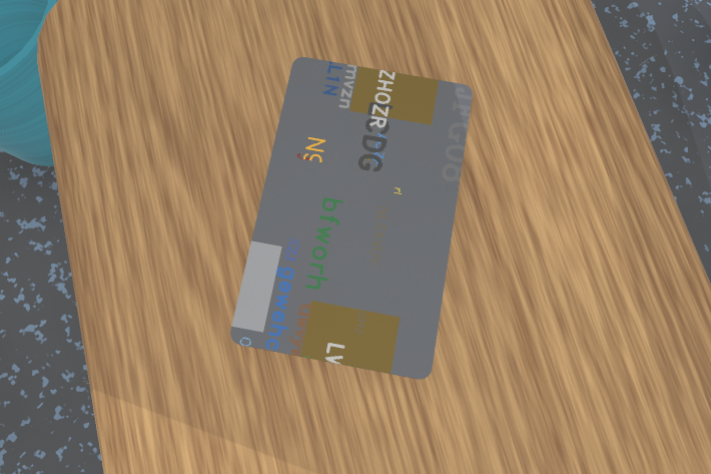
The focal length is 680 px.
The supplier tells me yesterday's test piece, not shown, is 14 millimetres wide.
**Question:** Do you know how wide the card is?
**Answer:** about 54 millimetres

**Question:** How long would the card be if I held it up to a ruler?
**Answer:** about 86 millimetres

